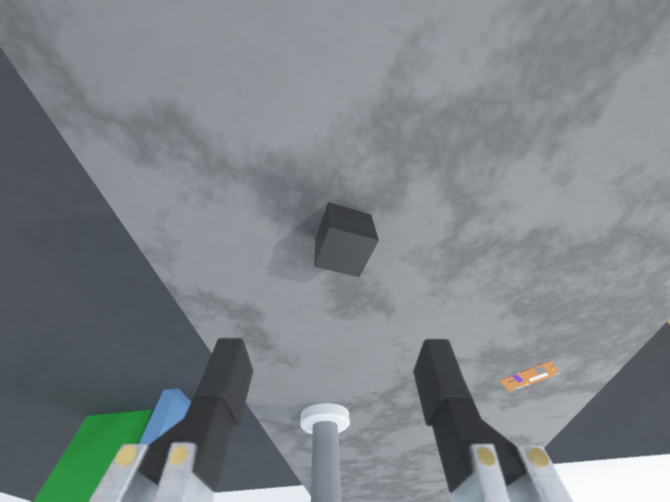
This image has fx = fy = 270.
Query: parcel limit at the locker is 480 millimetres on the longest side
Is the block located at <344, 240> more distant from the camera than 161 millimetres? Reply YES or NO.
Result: YES
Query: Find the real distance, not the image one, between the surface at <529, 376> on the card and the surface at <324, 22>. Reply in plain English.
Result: In the real scene, the surface at <529, 376> on the card and the surface at <324, 22> are separated by 564 millimetres, point to point.
